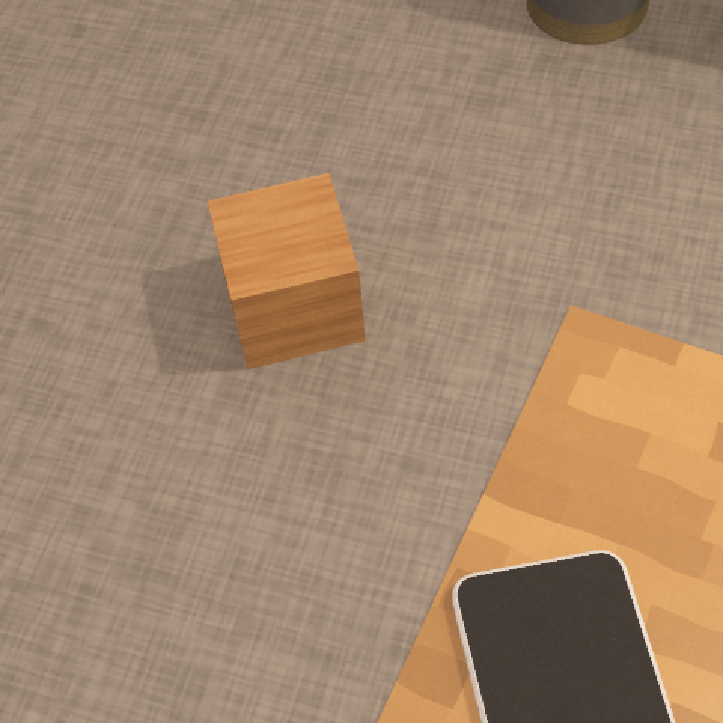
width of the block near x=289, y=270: 2 inches
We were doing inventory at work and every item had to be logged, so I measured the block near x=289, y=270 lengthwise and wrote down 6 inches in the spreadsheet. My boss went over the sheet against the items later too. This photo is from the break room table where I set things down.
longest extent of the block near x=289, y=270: 6 inches
